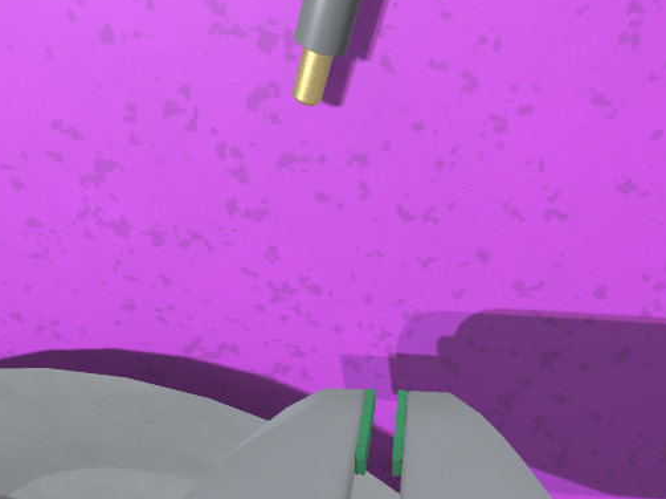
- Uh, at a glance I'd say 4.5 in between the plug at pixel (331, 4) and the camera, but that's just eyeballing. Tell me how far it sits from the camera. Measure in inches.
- 4 in
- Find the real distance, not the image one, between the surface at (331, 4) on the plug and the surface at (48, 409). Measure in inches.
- 5 in
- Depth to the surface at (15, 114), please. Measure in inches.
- 5.5 in
